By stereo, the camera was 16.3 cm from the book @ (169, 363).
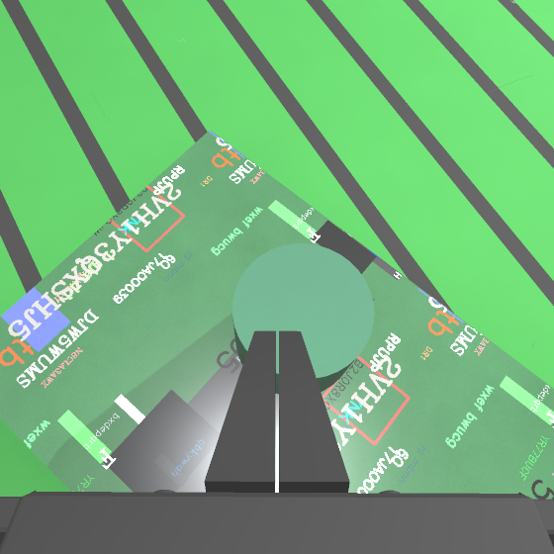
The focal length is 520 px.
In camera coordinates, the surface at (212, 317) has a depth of 16.9 cm.
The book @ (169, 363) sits 16.3 cm from the camera.
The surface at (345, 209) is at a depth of 20.5 cm.
